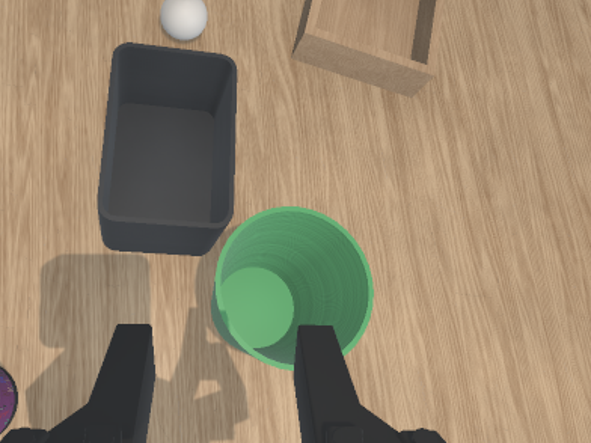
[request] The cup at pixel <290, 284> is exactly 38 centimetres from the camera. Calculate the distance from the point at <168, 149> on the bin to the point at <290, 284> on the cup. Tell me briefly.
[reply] 12.7 centimetres
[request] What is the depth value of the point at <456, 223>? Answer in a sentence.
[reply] It's 44.2 centimetres away.
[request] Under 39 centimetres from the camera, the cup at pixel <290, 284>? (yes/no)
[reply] Yes.
